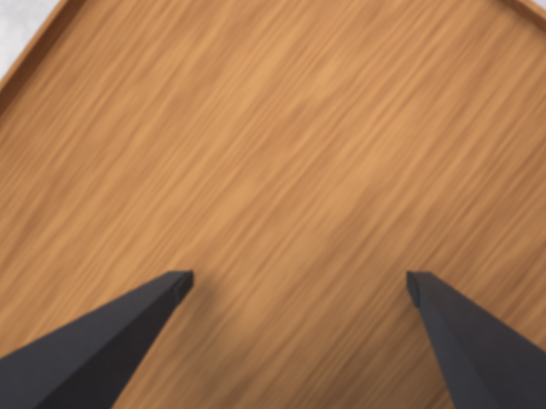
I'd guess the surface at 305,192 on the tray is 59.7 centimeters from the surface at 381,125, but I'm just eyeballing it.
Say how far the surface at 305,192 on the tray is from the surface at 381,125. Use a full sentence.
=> Taking depth into account, the surface at 305,192 on the tray and the surface at 381,125 are 4 centimeters apart.
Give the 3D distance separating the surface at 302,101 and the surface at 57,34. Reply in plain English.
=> Straight-line distance, the surface at 302,101 to the surface at 57,34: 10.9 centimeters.
